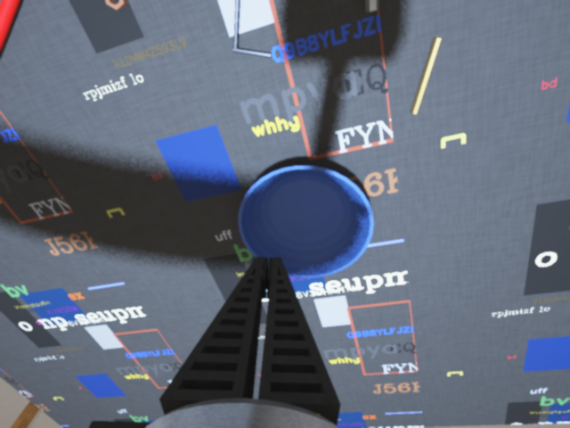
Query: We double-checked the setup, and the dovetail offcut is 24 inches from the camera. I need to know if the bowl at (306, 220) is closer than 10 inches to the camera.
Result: no
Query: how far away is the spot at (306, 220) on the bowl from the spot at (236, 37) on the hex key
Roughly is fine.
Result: Just about 6 inches.
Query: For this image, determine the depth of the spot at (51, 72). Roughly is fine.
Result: Close to 10 inches.
